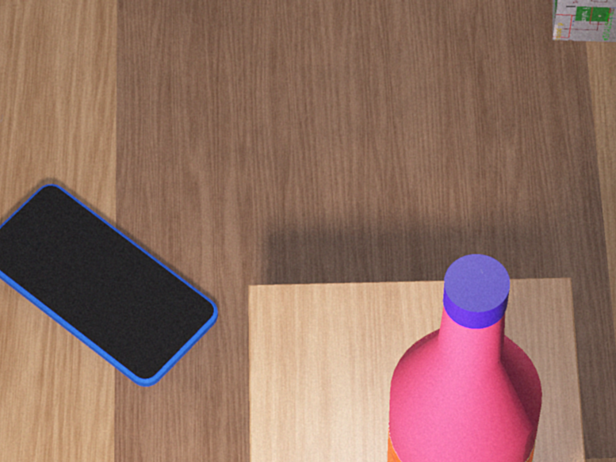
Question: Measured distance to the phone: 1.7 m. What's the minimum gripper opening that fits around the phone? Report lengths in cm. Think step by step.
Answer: Depth = 170.0 cm (from the question)
Endpoints: (63, 328), (131, 240)
Size in pixels = √((131 - 63)² + (328 - 240)²) = 111 px
Focal length ≈ 2410 px
Physical size = depth × size in pixels / focal length = 170.0 × 111 / 2410 = 7.8 cm
